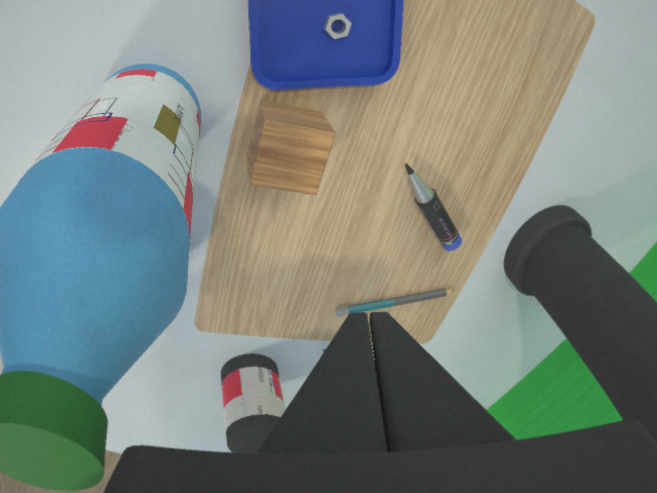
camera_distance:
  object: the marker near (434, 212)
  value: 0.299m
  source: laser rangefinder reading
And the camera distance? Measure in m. In camera coordinates, the marker near (434, 212) has a depth of 0.299m.
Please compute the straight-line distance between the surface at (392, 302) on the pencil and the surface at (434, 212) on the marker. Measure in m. The surface at (392, 302) on the pencil and the surface at (434, 212) on the marker are 0.093m apart.
